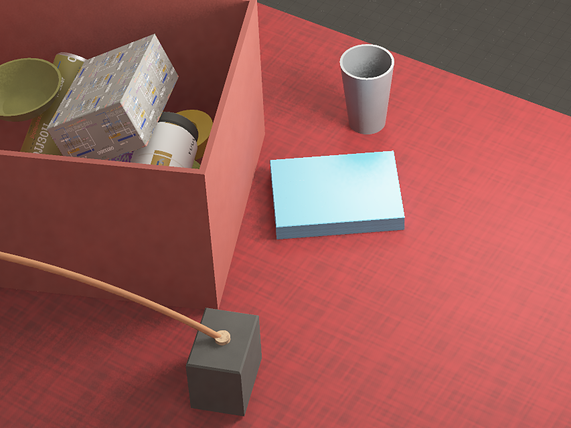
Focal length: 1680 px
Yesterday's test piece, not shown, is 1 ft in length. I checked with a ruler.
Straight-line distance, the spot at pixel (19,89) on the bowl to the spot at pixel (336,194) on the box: 1.3 ft.
